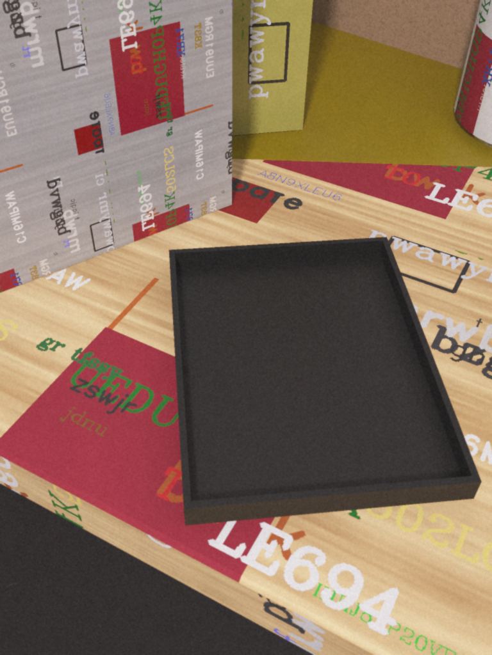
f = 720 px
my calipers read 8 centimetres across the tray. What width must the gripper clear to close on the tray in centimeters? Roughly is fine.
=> 8 centimetres
